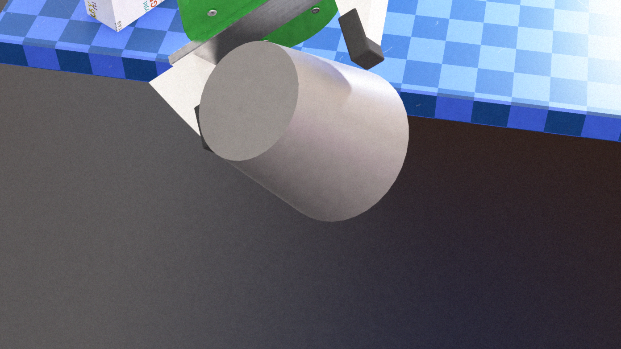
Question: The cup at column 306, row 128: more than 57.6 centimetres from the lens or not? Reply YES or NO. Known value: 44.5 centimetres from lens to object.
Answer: NO.

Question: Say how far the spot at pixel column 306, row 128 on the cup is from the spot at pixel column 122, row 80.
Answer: 174.9 centimetres.

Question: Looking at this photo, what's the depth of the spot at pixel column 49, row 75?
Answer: 215.5 centimetres.

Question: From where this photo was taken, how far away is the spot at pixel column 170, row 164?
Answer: 197.8 centimetres.

